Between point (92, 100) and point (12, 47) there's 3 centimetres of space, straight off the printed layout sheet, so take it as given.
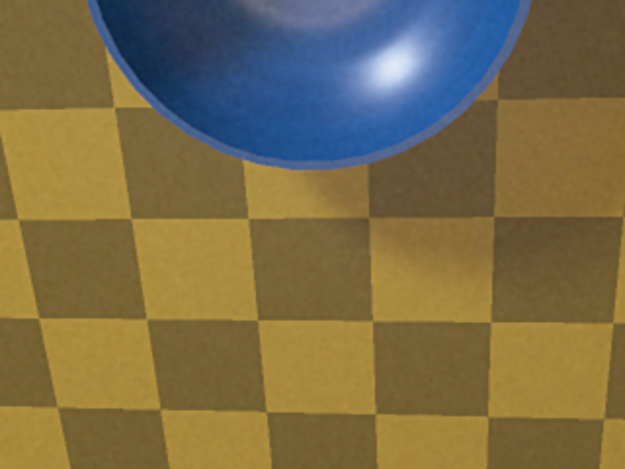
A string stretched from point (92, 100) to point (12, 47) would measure 3 centimetres.
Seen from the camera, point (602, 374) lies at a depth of 39.3 centimetres.
